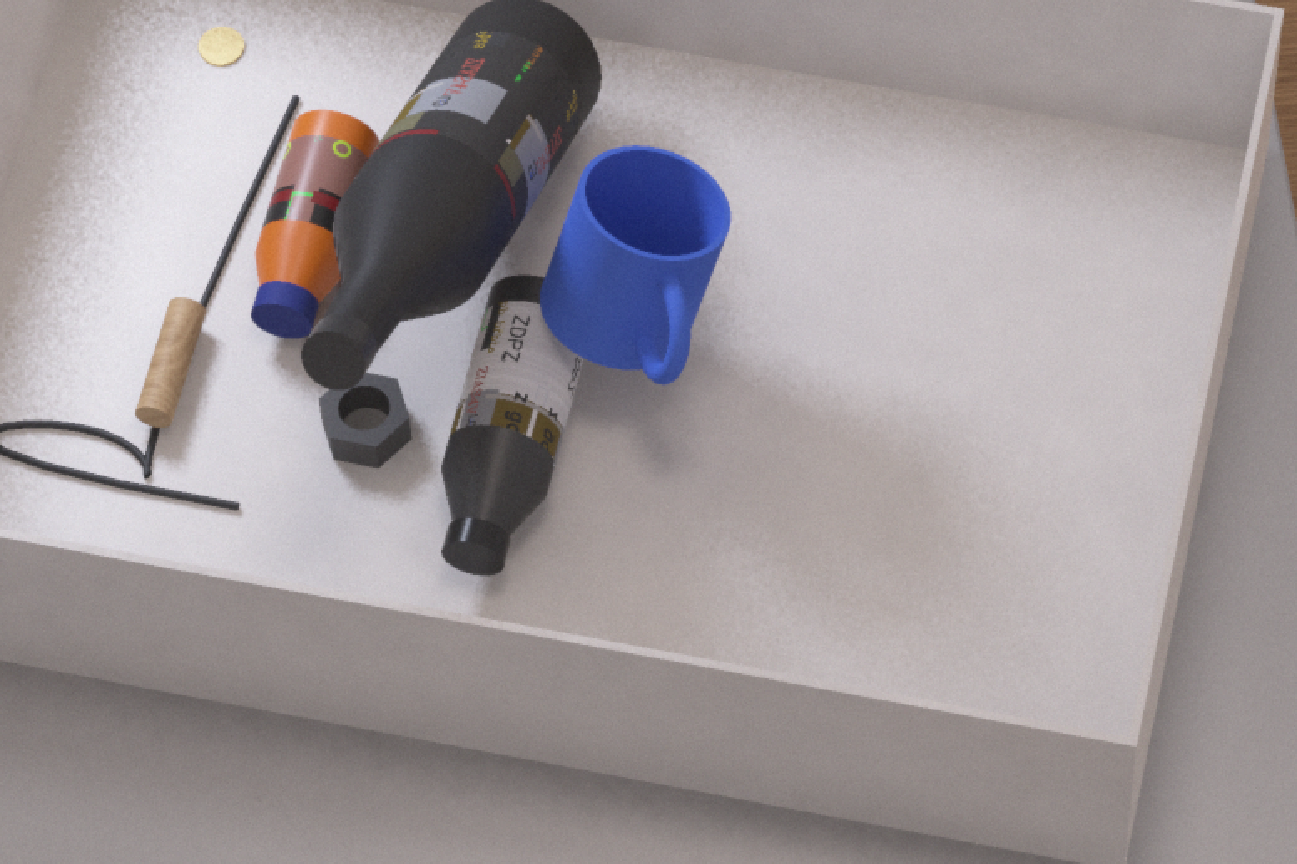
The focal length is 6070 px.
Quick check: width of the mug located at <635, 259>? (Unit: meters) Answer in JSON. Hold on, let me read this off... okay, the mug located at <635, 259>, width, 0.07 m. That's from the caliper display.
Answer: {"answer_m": 0.07}
